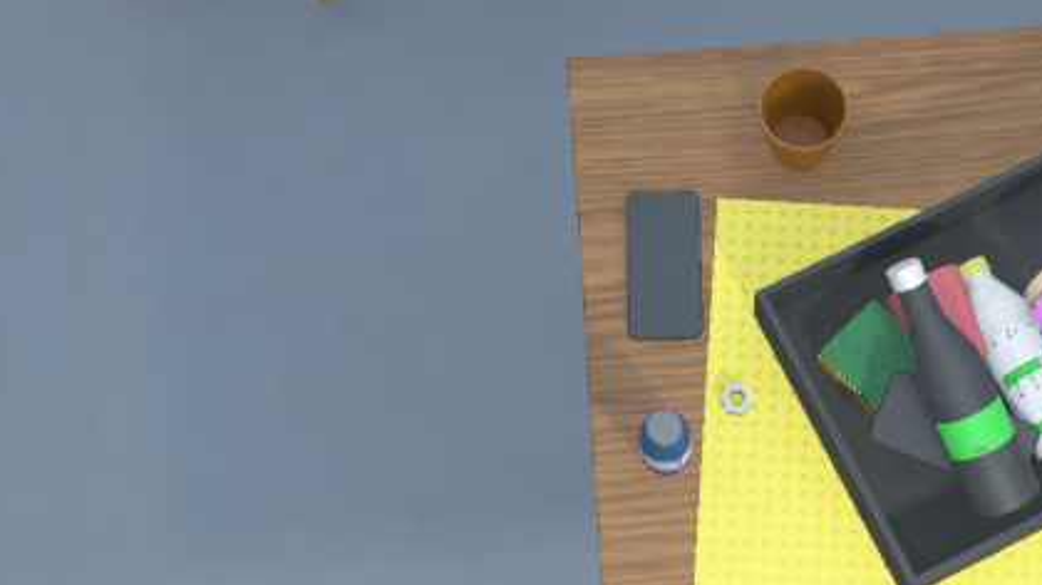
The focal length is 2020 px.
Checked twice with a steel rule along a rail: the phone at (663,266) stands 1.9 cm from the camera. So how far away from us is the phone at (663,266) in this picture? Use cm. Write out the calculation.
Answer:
1.9 cm can't be right, so I'll go by the picture.
Real size ≈ 6.7 cm
Endpoints: (628, 266), (700, 266)
Size in pixels = 700 - 628 = 72 px
Distance from the camera = focal length * real size / size in pixels = 2020 * 6.7 / 72 = 188.0 cm
